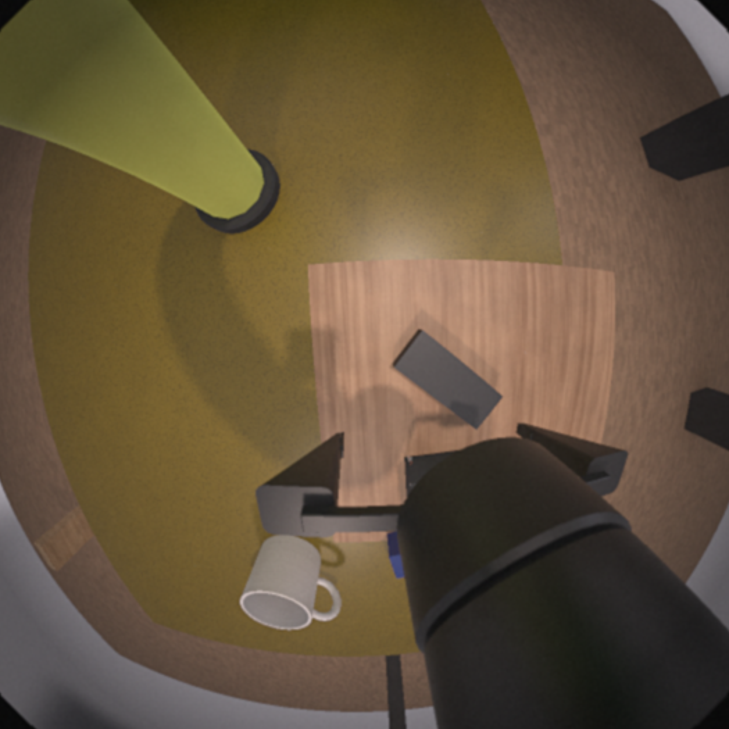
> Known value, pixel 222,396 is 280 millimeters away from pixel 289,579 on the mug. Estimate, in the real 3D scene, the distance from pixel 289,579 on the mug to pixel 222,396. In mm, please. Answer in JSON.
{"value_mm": 280}
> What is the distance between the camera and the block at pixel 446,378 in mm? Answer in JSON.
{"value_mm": 361}
